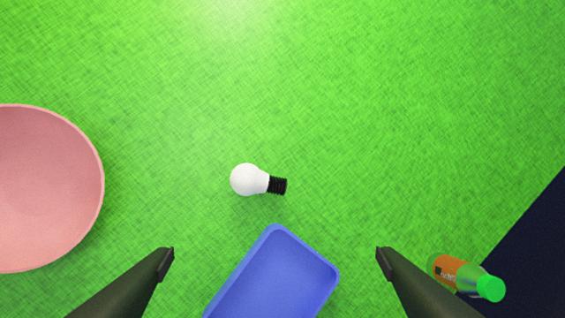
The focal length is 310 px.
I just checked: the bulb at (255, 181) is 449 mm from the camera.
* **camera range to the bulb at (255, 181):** 449 mm
